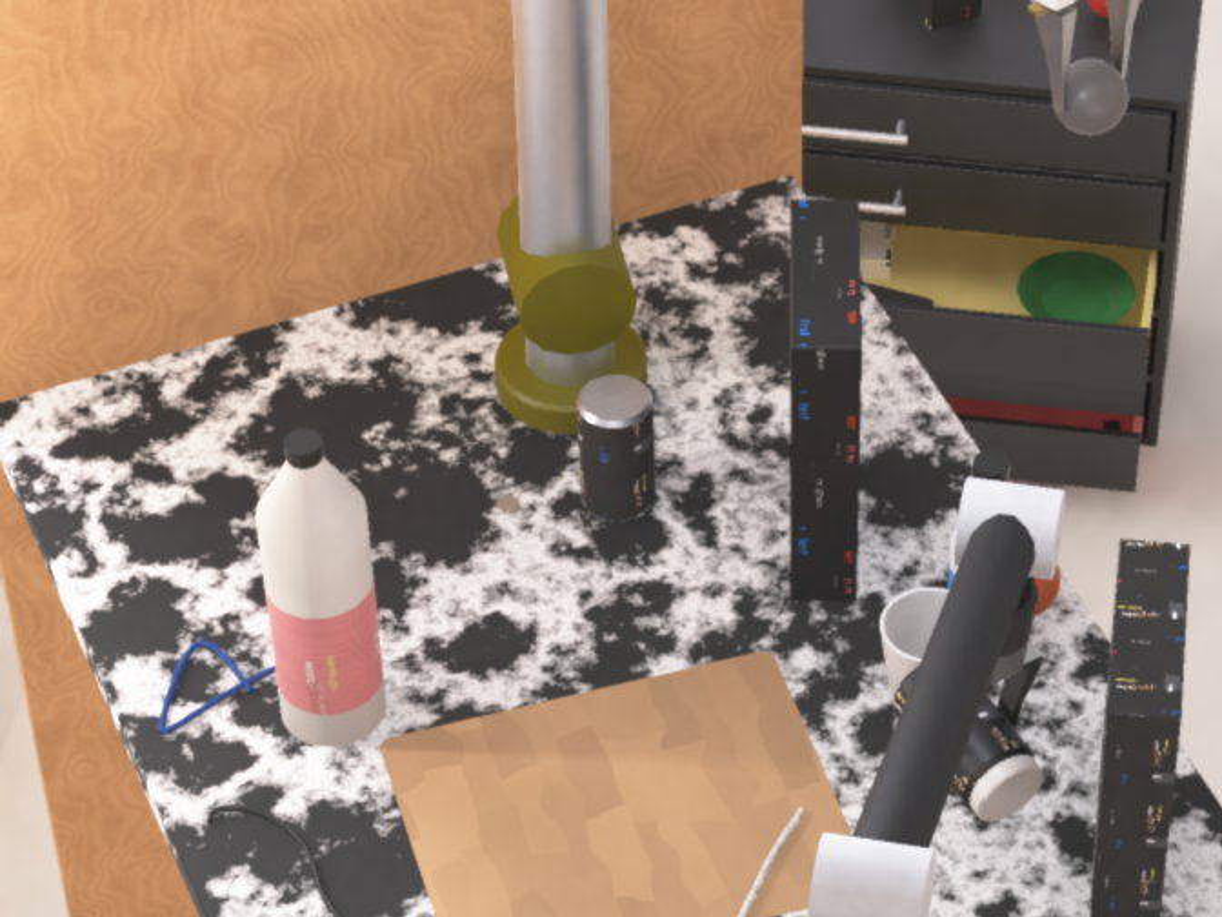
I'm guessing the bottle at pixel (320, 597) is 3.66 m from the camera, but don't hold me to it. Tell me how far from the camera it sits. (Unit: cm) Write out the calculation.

Physical span: about 8.6 cm
Endpoints: (266, 593), (372, 581)
Span in pixels = sqrt((372 - 266)^2 + (593 - 581)^2) = 107 px
Focal length: about 4040 px
Depth = focal length * physical span / span in pixels = 4040 * 8.6 / 107 = 324.7 cm
